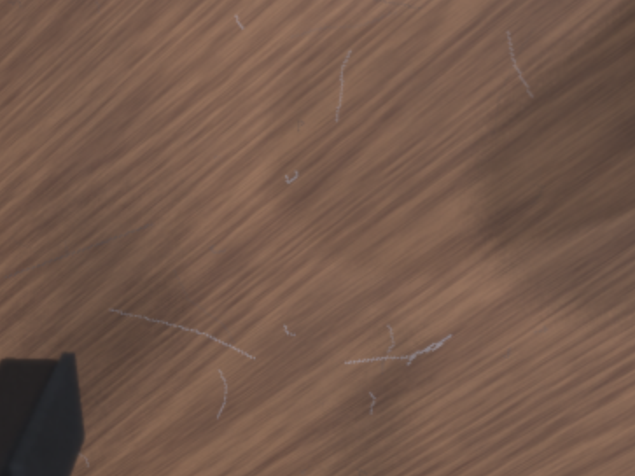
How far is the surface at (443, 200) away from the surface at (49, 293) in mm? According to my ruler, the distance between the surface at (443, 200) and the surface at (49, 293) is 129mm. 129
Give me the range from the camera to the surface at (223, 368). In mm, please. 273
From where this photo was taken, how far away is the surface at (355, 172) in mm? 246
